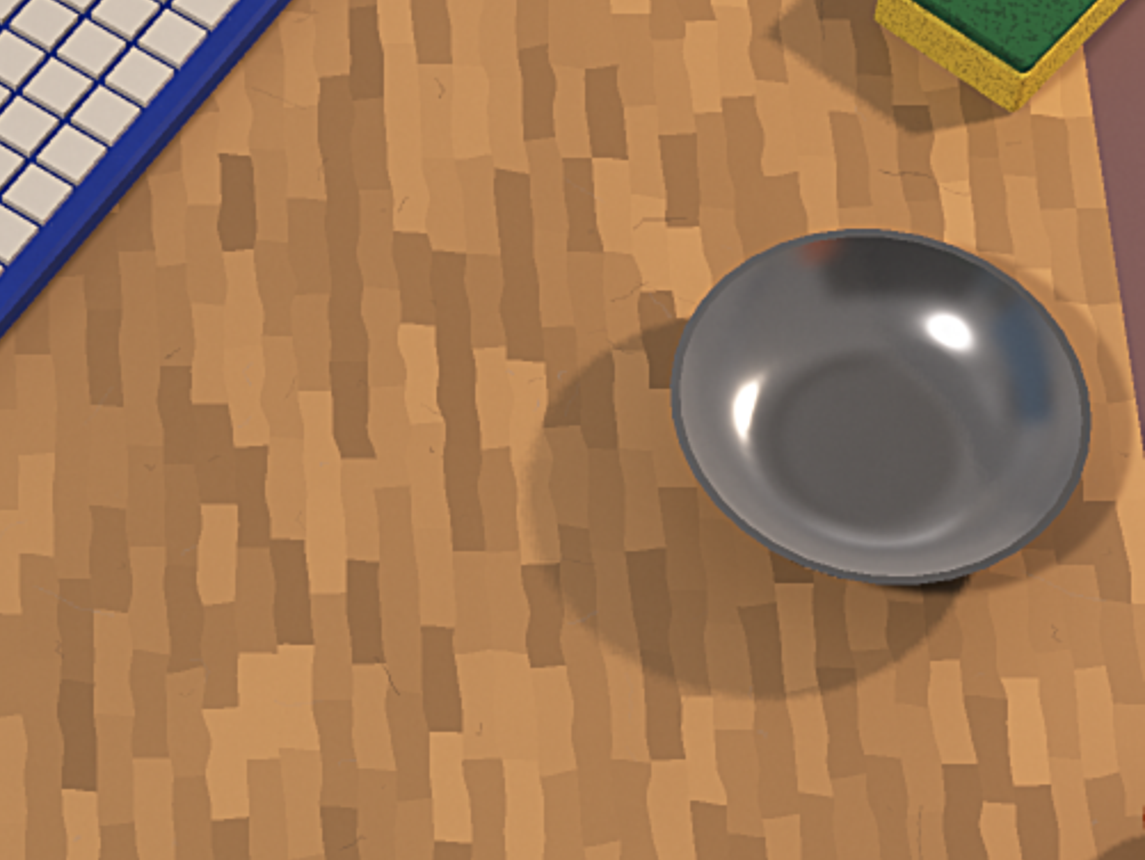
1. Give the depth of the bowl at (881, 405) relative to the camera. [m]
1.71
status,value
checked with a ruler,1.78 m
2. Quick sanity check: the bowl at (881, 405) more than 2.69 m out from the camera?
no
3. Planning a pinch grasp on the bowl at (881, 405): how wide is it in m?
0.14
